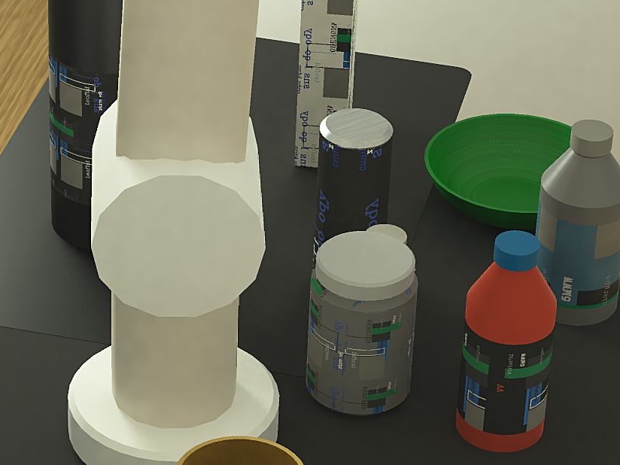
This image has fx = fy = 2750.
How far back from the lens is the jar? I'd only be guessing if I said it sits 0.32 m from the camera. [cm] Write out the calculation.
Physical size: about 7.3 cm
Opposite edges: (308, 319), (414, 327)
Apparent size = sqrt((414 - 308)^2 + (327 - 319)^2) = 106 px
Depth = focal length * physical size / apparent size = 2750 * 7.3 / 106 = 189.4 cm
